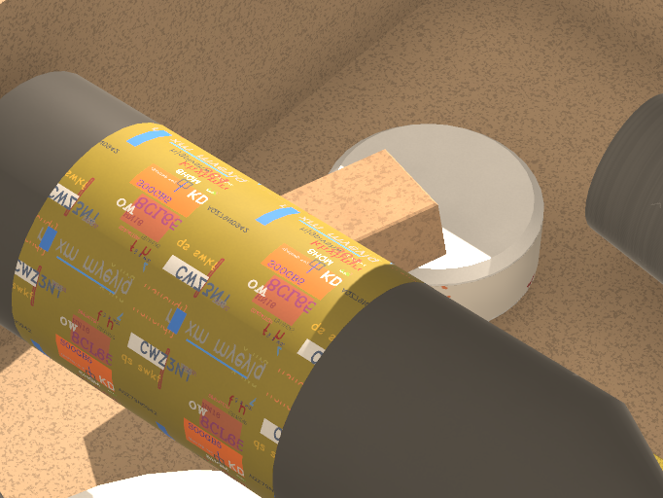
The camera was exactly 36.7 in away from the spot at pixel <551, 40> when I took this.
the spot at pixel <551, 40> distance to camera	36.7 in.
